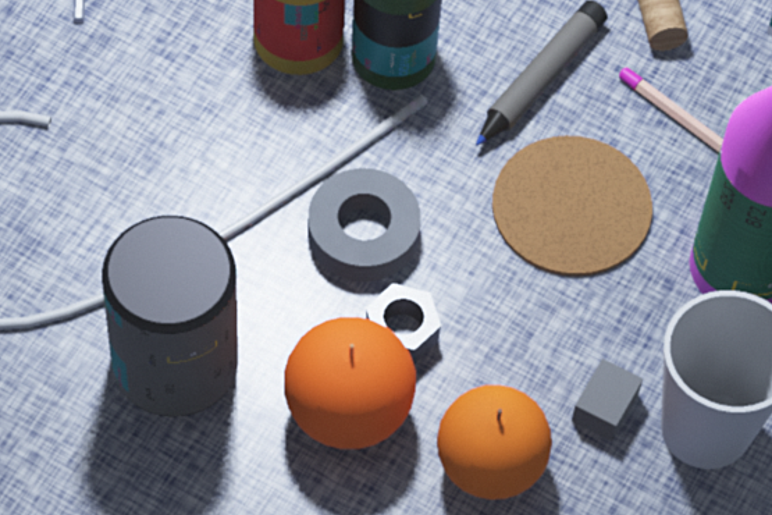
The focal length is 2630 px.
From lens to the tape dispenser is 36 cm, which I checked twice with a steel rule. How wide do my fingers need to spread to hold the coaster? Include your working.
Distance ≈ 157.3 cm
Edge pixels: (493, 206), (651, 206)
Span in pixels = 651 - 493 = 158 px
True span = distance · span in pixels / focal length = 157.3 · 158 / 2630 = 9.4 cm
